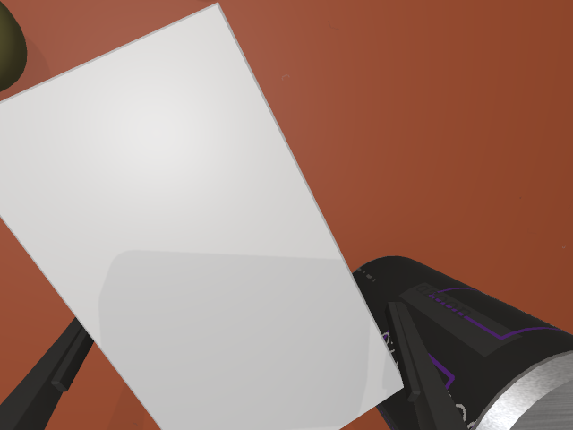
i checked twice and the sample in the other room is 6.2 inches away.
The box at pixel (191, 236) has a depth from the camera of 3.3 inches.
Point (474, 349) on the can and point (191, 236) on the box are 3.7 inches apart.
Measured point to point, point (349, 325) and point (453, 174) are 5.5 inches apart.
